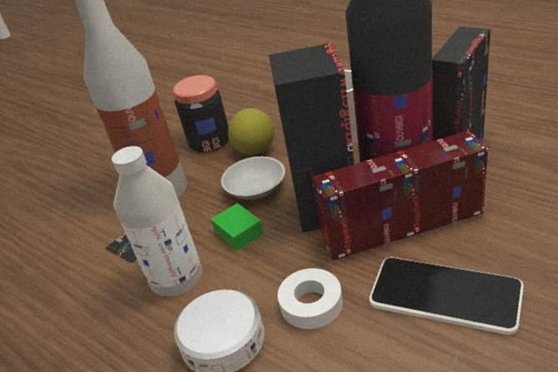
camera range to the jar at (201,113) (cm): 81.6
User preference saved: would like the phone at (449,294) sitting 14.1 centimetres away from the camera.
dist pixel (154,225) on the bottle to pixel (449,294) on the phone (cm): 30.3
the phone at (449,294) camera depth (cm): 56.2
